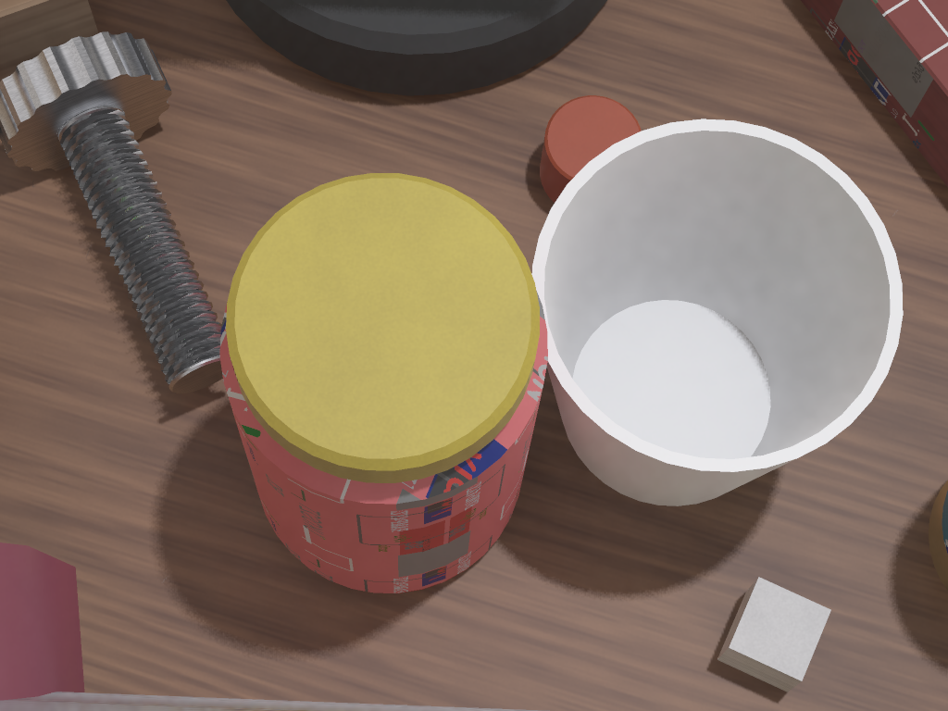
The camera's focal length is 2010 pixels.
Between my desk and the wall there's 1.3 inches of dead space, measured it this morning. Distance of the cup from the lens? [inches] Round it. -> approximately 22 inches
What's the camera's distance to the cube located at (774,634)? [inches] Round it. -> approximately 20 inches
